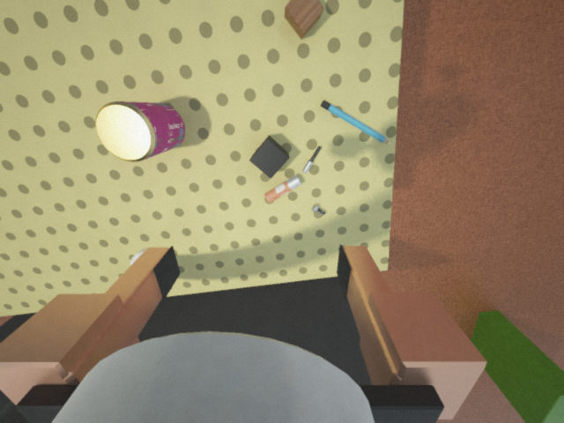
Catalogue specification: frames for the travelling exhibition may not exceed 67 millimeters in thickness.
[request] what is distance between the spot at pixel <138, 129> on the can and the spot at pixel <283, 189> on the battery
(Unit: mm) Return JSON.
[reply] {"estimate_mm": 233}
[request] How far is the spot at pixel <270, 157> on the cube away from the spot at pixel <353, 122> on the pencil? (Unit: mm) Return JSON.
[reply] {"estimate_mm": 153}
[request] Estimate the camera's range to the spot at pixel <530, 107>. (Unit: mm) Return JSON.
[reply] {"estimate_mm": 1184}
